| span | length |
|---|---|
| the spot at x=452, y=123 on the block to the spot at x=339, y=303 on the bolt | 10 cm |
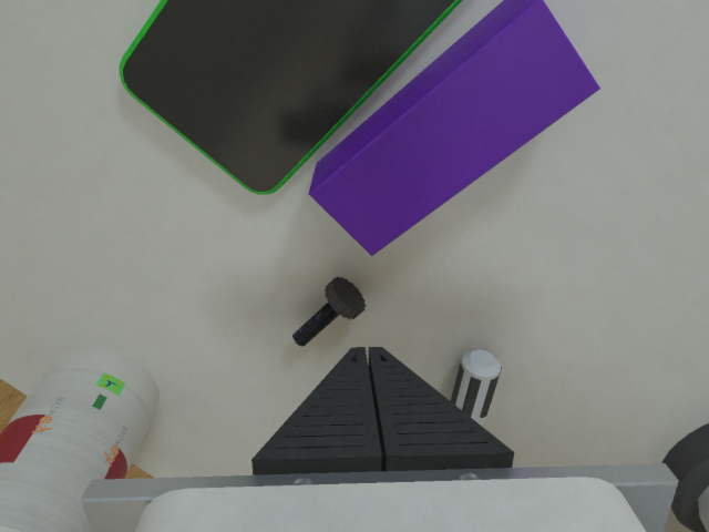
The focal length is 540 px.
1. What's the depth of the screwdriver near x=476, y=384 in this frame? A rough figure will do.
27 cm
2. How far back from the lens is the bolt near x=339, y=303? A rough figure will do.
25 cm
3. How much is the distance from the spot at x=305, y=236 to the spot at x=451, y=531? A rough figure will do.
17 cm
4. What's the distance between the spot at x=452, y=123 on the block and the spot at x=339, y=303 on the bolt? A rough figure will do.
10 cm
